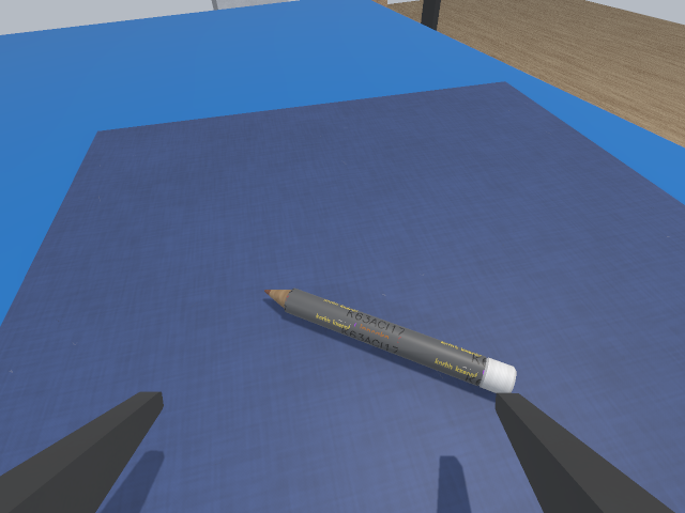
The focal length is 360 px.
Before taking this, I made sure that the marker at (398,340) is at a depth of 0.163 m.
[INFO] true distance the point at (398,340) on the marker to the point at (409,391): 0.023 m.
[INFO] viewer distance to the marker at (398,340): 0.163 m.
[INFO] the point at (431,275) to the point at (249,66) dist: 0.39 m.
